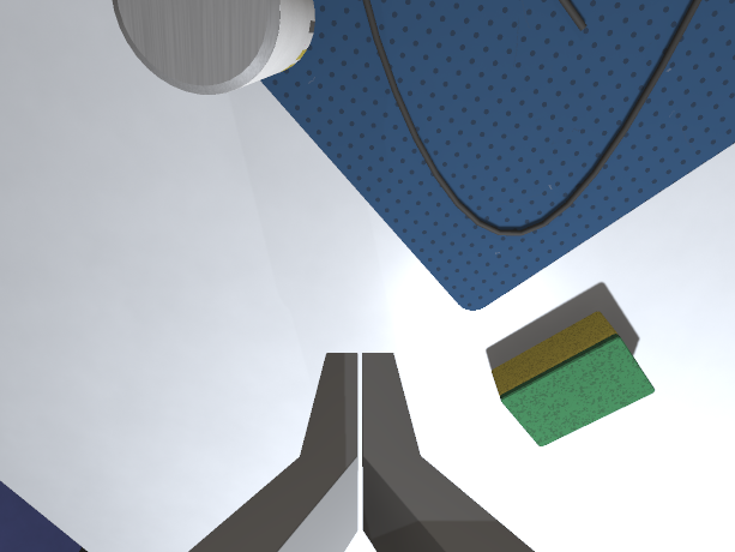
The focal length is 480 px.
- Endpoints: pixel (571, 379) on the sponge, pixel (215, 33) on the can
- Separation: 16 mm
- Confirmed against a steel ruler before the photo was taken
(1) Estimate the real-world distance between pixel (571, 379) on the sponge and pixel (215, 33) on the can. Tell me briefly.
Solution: About 330 mm, going by the photo. Is 16 mm a typo?
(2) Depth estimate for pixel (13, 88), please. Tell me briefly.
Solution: Estimated at 314 mm.
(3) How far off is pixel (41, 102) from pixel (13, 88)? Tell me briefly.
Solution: Close to 18 mm.
